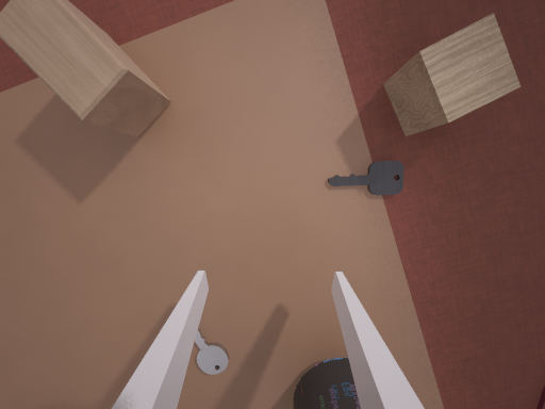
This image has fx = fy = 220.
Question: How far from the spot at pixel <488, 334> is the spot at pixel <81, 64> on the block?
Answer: 31 centimeters.

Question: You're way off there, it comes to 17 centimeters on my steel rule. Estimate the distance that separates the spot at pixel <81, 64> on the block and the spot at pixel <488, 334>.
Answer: 17 centimeters.

